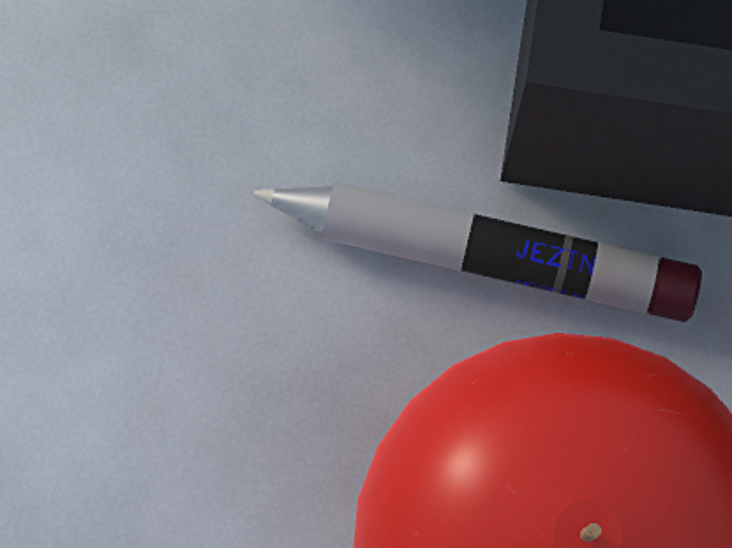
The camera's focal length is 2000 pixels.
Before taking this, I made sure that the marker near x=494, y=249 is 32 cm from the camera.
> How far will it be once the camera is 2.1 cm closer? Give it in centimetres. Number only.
29.9
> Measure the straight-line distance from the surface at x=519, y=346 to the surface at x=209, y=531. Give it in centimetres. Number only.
6.6
